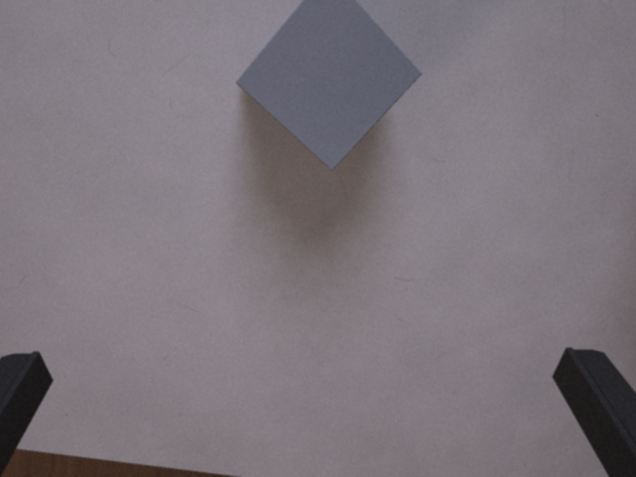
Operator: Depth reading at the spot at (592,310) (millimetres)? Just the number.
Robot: 221
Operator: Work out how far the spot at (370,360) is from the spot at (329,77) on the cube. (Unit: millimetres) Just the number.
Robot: 136
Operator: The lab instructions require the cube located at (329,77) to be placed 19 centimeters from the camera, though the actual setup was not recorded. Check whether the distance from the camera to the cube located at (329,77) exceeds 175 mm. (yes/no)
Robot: No
